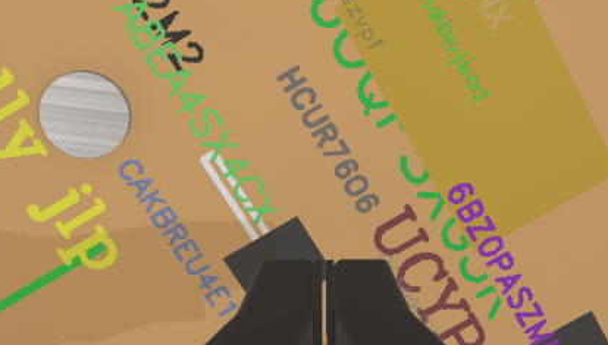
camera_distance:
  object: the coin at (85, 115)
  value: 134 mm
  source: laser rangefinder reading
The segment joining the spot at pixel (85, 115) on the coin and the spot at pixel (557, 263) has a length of 102 mm.
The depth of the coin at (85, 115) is 134 mm.
